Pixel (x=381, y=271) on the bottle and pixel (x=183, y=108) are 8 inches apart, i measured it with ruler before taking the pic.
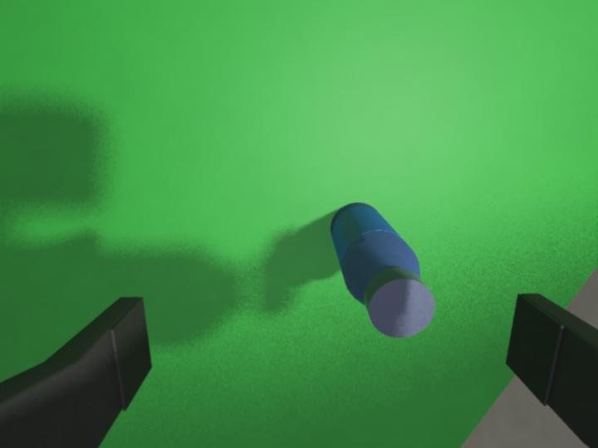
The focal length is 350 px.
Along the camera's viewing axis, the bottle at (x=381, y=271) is 7 inches out.
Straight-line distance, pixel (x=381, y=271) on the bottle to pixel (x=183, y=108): 8 inches.
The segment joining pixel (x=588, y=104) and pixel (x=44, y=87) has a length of 17 inches.
